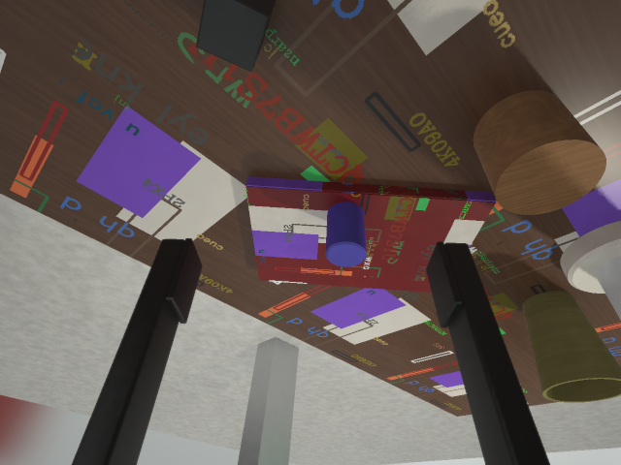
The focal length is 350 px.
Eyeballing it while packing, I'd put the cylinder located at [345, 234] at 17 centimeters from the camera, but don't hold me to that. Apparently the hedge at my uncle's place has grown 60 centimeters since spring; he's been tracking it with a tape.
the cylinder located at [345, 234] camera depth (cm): 25.7
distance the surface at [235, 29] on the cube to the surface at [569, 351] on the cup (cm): 38.8
